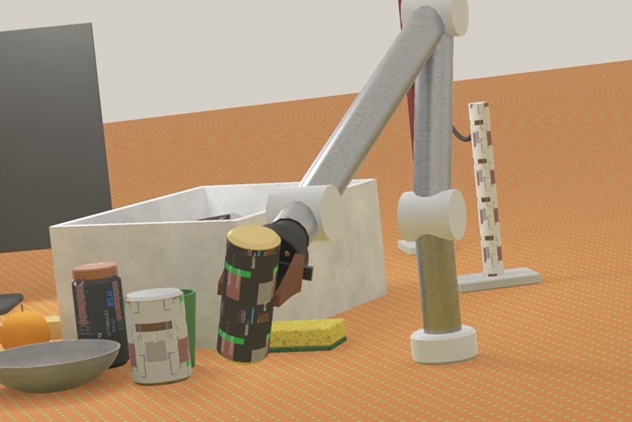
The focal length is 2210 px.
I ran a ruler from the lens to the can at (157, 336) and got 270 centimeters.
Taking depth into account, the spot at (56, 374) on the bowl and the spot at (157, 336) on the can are 13 centimeters apart.
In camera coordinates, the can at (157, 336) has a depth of 270 centimeters.
